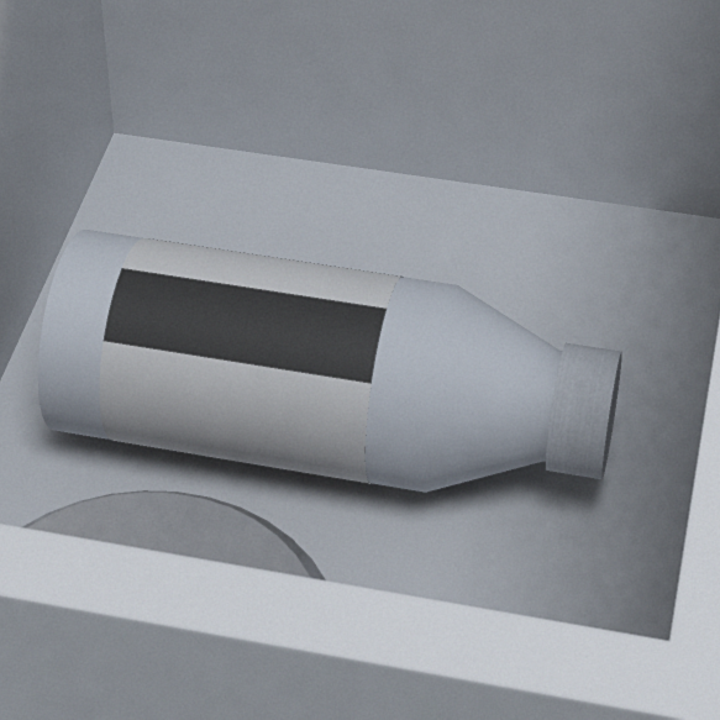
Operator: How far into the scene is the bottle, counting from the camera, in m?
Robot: The depth is 0.534 m.
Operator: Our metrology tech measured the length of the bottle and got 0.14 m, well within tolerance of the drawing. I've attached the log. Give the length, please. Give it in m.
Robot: 0.14 m end to end.
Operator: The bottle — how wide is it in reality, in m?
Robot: 0.051 m wide.
